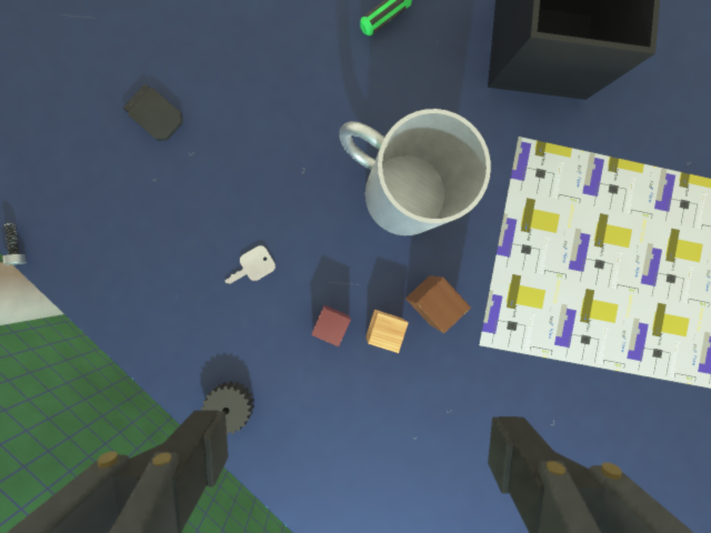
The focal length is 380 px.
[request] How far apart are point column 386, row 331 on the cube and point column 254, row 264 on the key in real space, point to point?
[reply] 13.7 centimeters
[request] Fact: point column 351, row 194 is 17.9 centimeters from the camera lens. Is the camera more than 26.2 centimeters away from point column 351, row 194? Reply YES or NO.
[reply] NO
